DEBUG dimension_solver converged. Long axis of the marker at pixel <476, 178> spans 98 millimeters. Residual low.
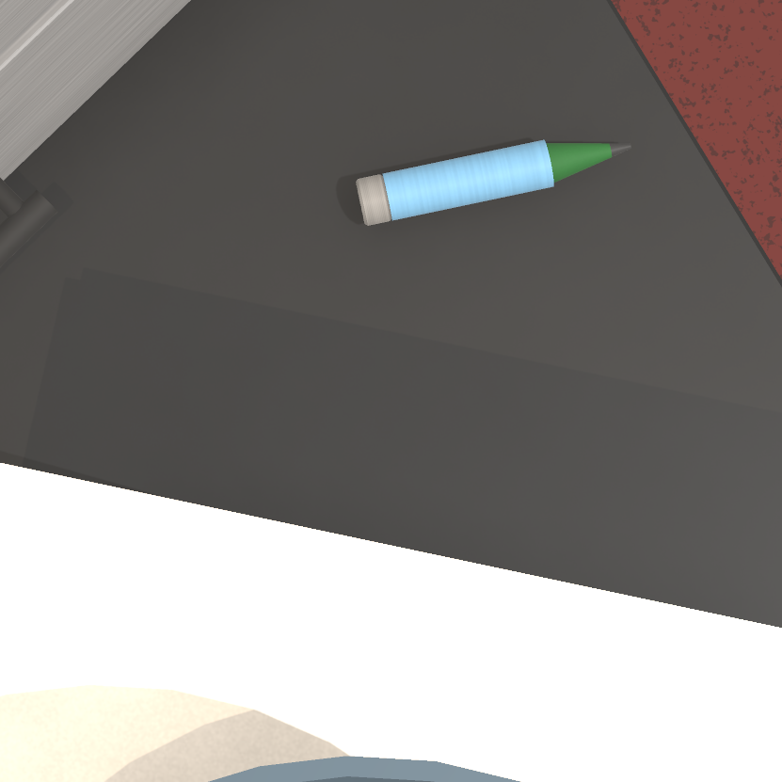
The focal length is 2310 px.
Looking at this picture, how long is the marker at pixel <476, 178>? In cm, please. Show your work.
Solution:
Physical span ~ 9.8 cm (from the question)
There's nothing to calculate: the length is 9.8 cm.
